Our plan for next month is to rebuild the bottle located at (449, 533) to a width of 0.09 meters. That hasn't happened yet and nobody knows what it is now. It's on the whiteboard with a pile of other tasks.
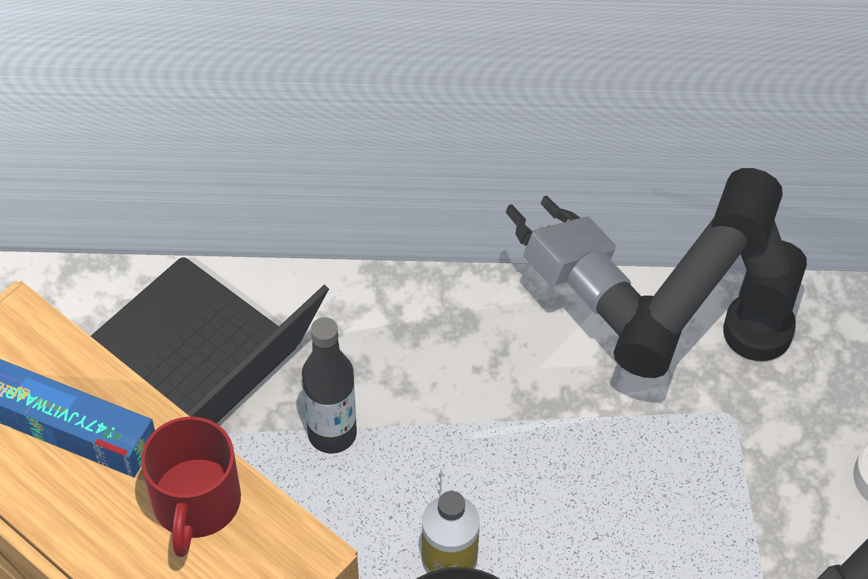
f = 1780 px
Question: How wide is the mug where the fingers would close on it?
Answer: 0.08 meters

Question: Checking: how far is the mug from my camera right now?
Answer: 1.63 meters

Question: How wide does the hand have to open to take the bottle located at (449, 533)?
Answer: 0.06 meters

